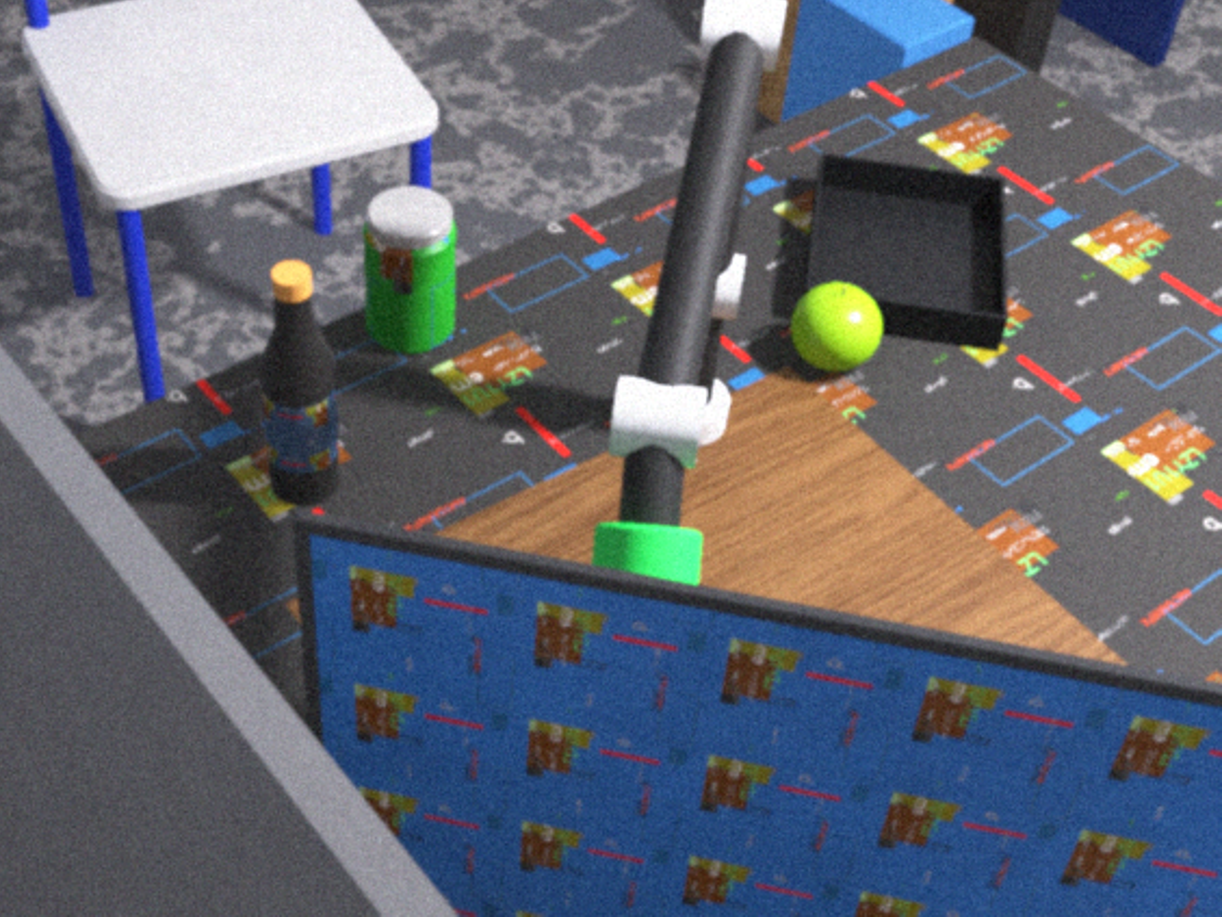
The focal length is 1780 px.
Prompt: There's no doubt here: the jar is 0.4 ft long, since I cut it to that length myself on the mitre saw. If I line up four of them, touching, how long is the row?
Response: 1.6 ft

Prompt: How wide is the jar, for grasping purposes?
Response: 0.2 ft

